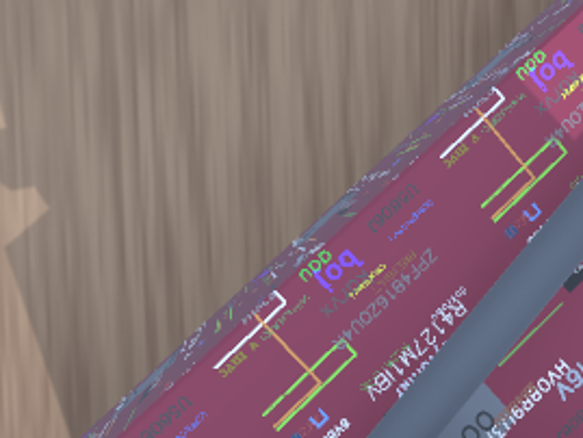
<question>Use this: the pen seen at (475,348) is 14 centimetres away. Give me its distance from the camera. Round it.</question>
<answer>14 centimetres</answer>
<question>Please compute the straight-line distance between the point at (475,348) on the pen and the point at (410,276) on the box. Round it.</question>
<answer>2 centimetres</answer>
